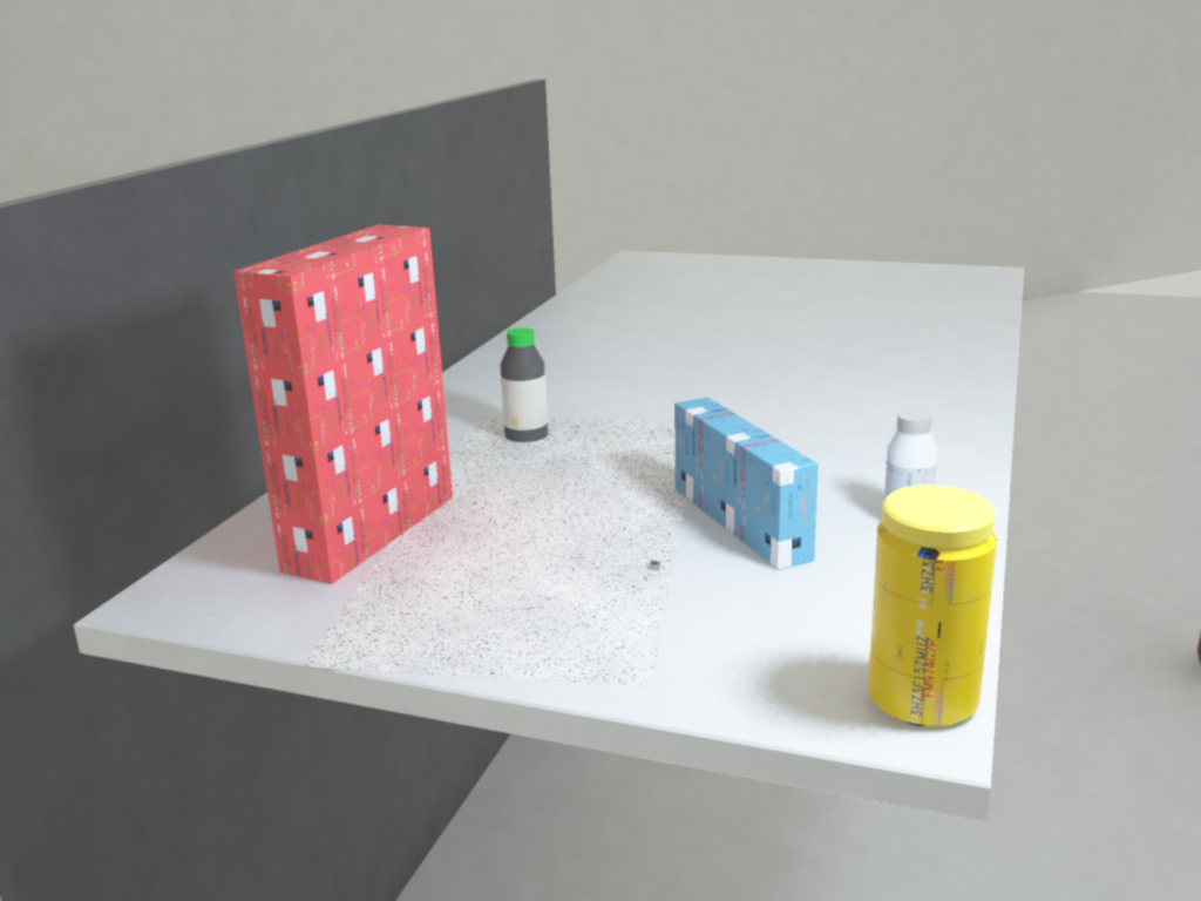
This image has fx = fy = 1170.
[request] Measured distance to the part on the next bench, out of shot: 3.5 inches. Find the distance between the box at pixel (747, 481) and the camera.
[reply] ~40.1 inches.
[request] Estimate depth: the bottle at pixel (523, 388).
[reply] ~50.1 inches.
